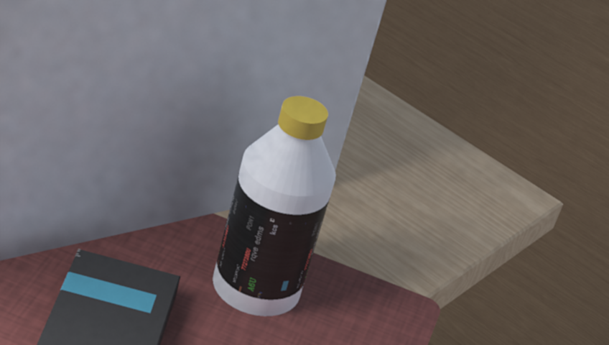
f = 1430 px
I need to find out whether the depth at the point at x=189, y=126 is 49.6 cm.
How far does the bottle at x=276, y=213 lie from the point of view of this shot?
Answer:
Roughly 91.8 cm
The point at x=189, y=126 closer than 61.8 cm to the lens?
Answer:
No
